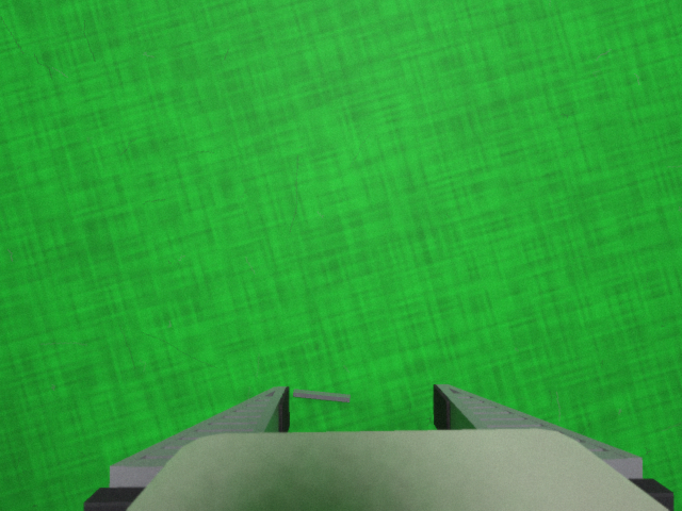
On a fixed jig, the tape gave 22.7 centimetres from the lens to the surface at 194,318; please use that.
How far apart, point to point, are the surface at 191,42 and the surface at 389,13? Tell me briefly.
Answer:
12.9 centimetres
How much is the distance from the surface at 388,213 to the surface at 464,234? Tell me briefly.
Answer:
Straight line: 5.1 centimetres.
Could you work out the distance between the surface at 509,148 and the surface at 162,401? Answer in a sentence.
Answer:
It comes to 27.6 centimetres.
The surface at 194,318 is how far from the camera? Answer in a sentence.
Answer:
The depth is 22.7 centimetres.
